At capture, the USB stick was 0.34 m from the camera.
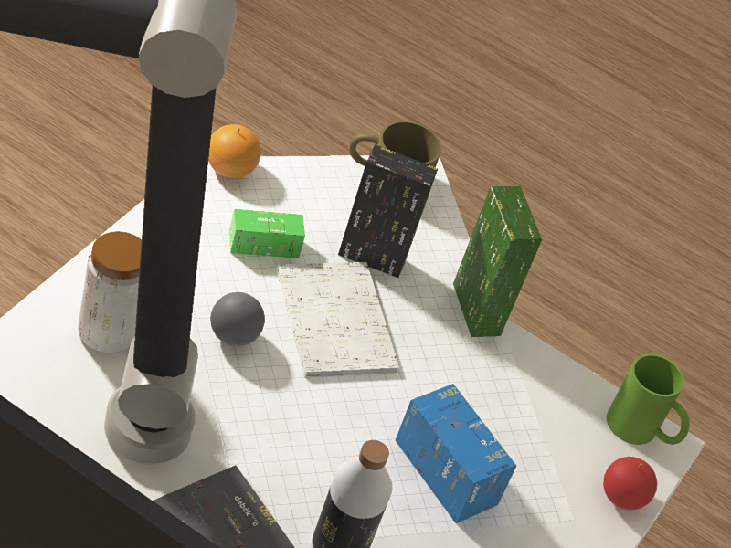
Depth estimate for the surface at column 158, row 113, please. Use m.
1.6 meters
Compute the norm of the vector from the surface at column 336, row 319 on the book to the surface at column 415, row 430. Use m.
0.21 meters
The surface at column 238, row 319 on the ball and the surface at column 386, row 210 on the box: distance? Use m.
0.25 meters
